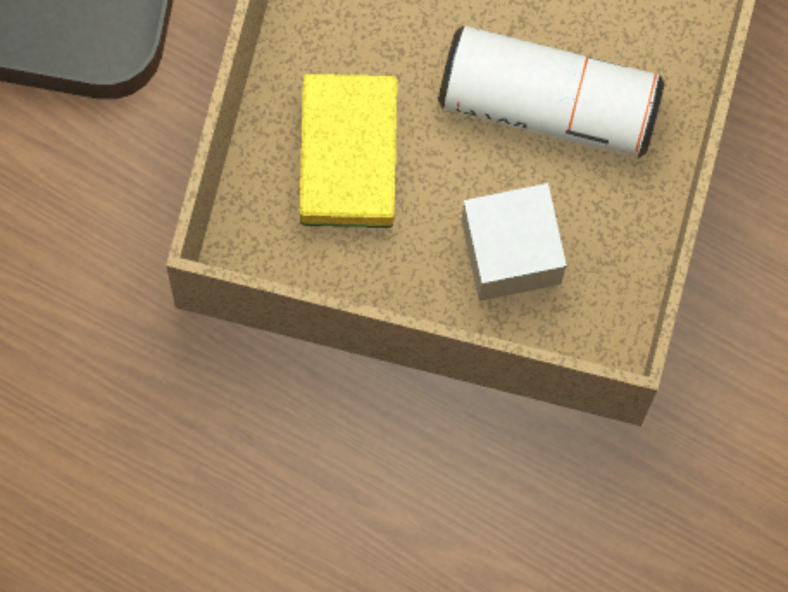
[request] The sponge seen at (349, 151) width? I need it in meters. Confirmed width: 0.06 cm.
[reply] I think there's been a mix-up: it looks like 0.06 meters, not 0.06 cm.
